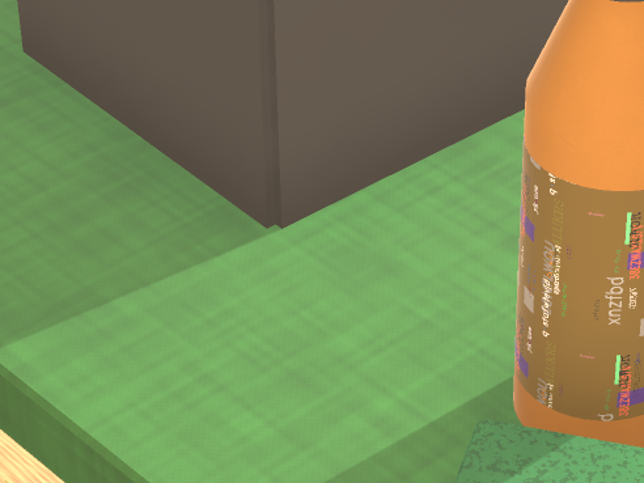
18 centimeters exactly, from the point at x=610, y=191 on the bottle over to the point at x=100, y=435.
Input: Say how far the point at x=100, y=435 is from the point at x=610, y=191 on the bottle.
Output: 18 centimeters
